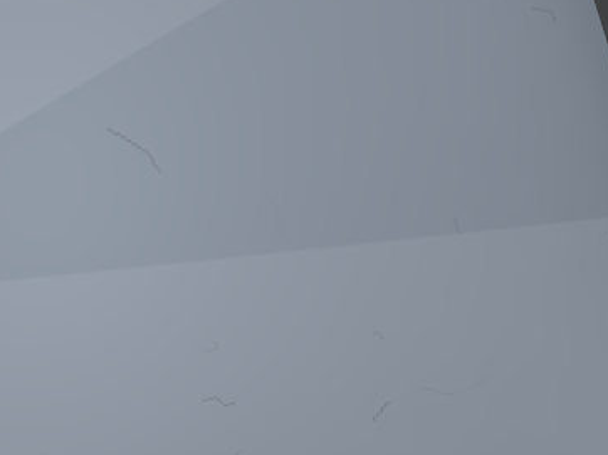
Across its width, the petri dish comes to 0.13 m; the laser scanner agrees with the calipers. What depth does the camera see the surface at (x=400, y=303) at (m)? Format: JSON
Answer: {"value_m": 0.127}
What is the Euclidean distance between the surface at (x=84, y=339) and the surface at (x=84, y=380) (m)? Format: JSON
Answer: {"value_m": 0.006}
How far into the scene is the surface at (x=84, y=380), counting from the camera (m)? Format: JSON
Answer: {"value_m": 0.129}
